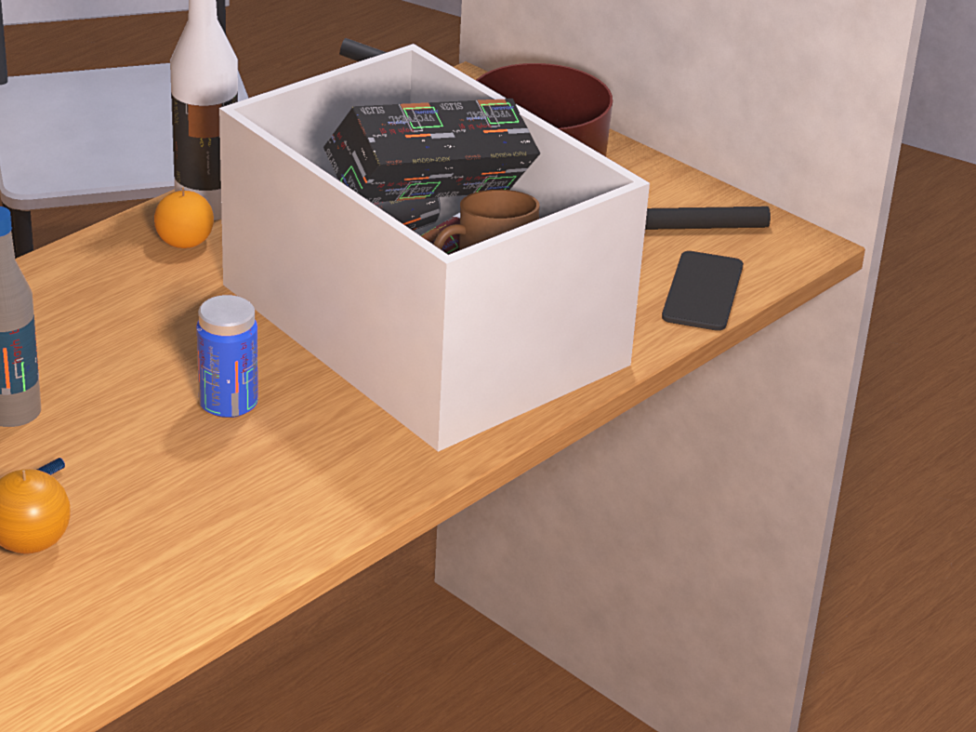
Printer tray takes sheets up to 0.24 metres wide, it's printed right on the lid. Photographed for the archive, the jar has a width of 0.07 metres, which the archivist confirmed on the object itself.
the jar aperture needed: 0.07 metres
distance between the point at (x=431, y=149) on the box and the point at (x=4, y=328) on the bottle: 0.55 metres
